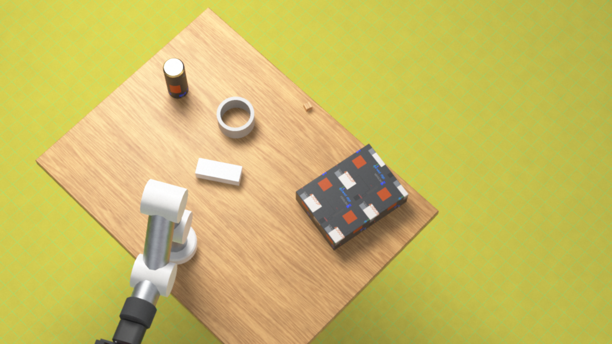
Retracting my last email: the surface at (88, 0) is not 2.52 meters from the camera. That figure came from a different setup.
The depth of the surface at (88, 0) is 4.17 meters.
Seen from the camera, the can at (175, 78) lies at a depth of 3.01 meters.
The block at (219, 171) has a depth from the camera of 3.02 meters.
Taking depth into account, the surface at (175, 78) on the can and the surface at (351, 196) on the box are 0.52 meters apart.
